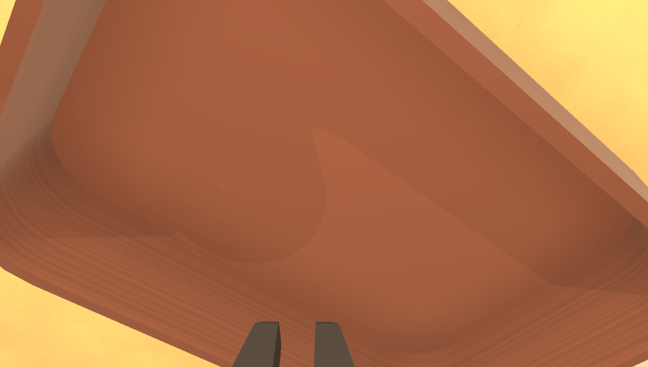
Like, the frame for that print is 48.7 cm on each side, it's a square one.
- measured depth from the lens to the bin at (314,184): 21 cm
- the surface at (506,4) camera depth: 16.4 cm
